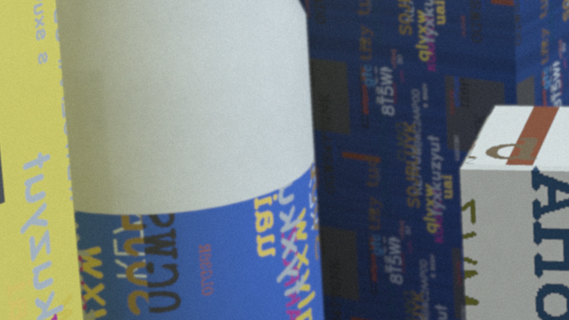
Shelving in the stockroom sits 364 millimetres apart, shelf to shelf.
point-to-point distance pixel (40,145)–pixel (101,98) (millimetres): 105
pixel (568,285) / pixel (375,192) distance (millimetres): 237
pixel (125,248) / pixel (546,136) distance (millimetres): 140
